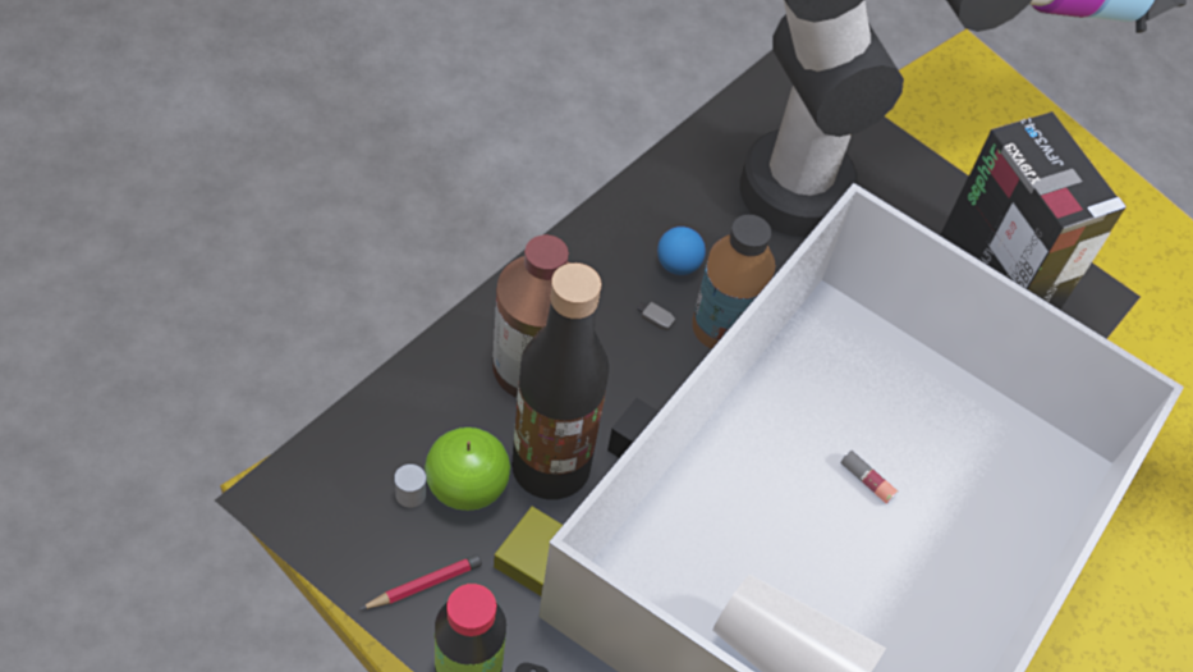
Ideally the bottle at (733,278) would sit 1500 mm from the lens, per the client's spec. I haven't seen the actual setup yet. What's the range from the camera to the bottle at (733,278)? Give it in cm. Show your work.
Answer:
Physical span ≈ 4.5 cm
Edge pixels: (708, 261), (753, 299)
Apparent span = √((753 - 708)² + (299 - 261)²) = 59 px
Focal length ≈ 1390 px
Distance = focal length · physical span / apparent span = 1390 · 4.5 / 59 = 106.0 cm
